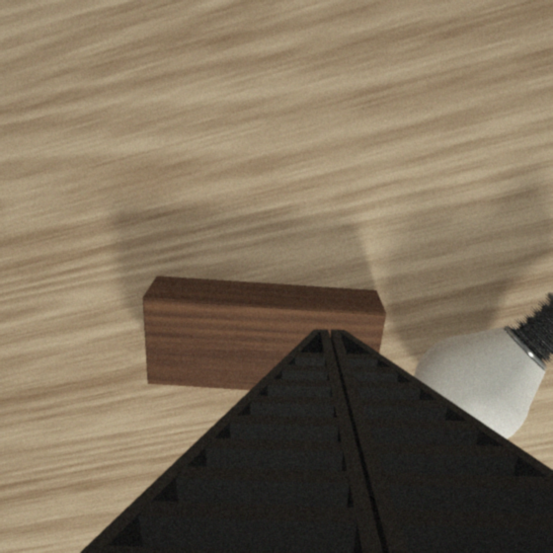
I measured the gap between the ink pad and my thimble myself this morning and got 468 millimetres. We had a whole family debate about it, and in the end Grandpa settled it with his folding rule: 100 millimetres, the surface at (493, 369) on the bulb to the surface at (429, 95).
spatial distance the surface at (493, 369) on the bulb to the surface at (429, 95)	100 millimetres.
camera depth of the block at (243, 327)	174 millimetres.
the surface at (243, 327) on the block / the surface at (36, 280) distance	92 millimetres.
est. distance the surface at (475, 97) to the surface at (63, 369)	203 millimetres.
